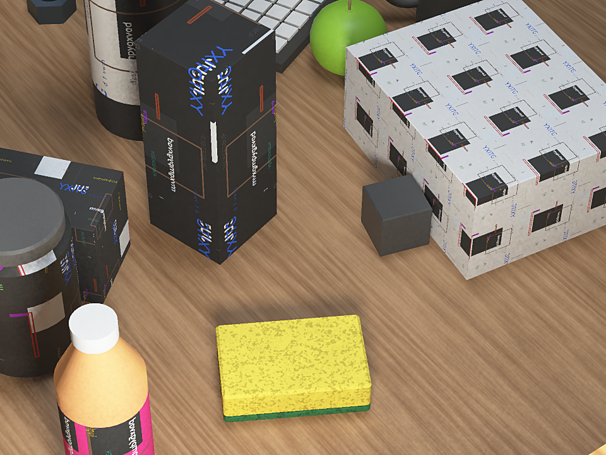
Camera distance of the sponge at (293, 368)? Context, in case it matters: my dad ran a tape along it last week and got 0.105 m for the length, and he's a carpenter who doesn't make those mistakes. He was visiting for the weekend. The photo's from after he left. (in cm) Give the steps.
Real size = 10.5 cm (your figure)
Opposite edges: (219, 374), (367, 362)
Apparent size = √((367 − 219)² + (374 − 362)²) = 148 px
Focal length ≈ 1650 px
Depth = focal length × real size ÷ apparent size = 1650 × 10.5 ÷ 148 = 117.1 cm
